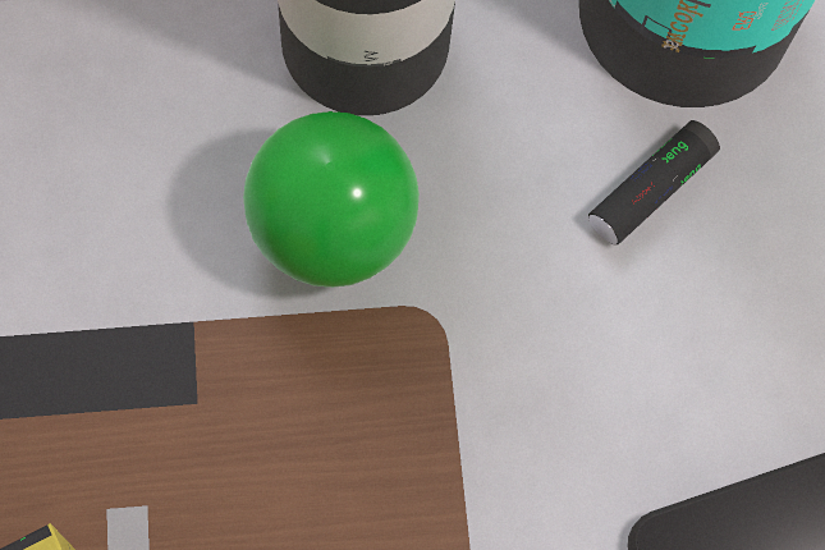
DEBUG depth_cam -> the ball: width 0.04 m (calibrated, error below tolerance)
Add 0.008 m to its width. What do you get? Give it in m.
0.048 m
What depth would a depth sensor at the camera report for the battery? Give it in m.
0.402 m
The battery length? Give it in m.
0.038 m
